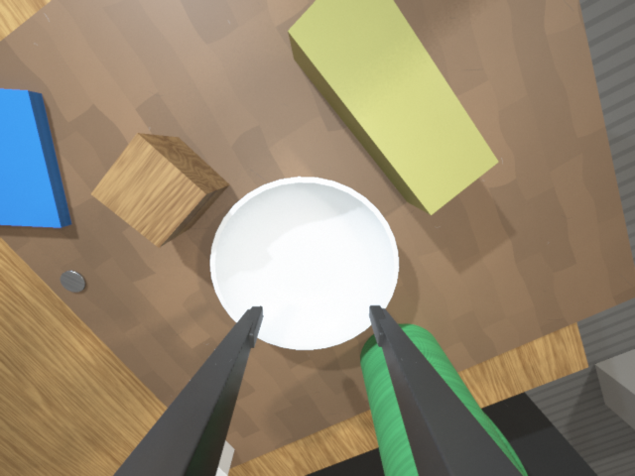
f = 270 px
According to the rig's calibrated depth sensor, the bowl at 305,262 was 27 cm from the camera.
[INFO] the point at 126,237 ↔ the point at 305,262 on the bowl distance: 18 cm.
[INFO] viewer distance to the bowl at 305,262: 27 cm.
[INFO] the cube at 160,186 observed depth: 19 cm.
